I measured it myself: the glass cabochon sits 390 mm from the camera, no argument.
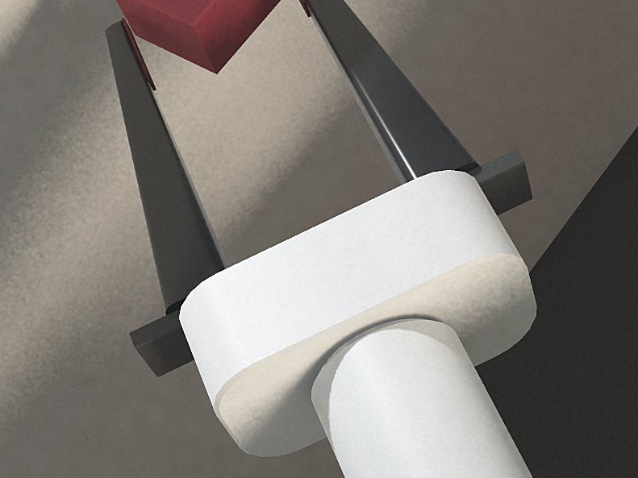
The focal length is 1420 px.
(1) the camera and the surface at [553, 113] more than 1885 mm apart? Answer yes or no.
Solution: No
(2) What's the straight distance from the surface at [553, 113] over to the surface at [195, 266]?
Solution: Approximately 916 mm
